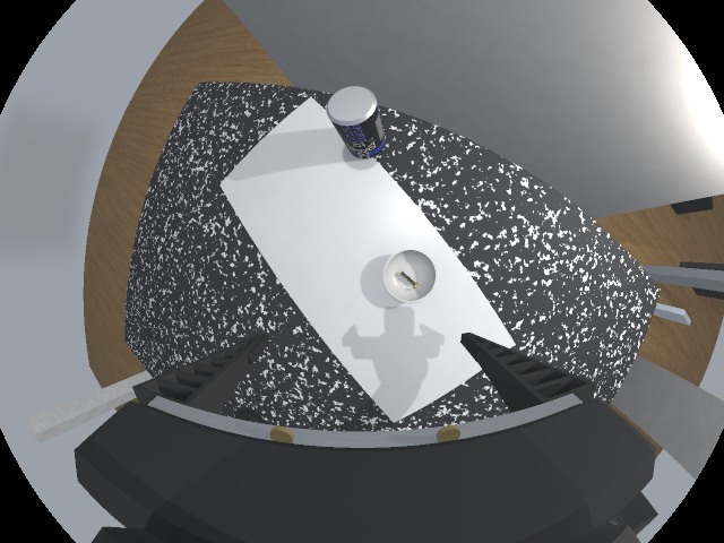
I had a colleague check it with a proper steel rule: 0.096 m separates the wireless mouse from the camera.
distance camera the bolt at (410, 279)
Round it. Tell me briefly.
0.37 m, roughly.
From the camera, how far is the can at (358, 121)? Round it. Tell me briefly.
About 0.26 m.
